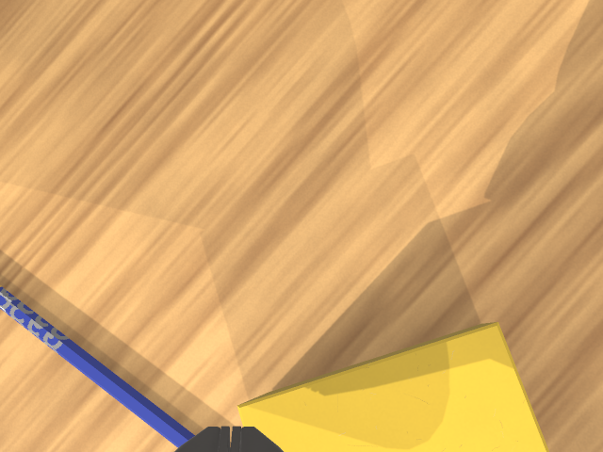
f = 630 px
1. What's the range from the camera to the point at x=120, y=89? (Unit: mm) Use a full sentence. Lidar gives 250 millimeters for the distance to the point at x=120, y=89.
The point at x=120, y=89 is at a depth of 250 millimeters.
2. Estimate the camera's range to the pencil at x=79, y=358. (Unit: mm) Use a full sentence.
The camera sees the pencil at x=79, y=358 at a depth of 227 millimeters.
